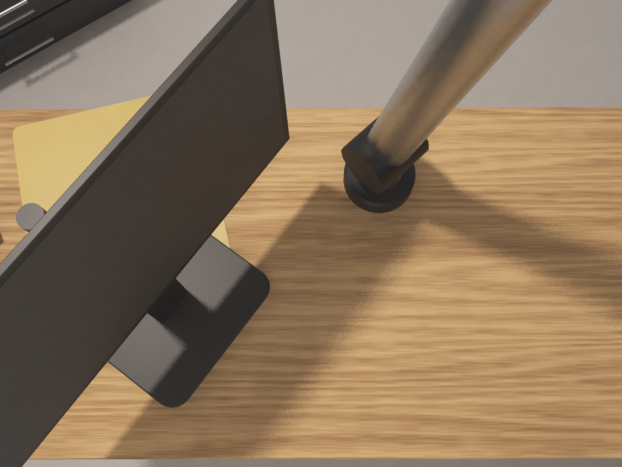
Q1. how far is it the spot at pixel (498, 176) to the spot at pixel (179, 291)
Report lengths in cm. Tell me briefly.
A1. That's roughly 48.7 centimeters.

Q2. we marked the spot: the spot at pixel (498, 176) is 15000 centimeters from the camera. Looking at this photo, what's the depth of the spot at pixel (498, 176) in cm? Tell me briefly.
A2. It looks closer to 95.5 centimeters, so I'd double-check that 15000 centimeters.

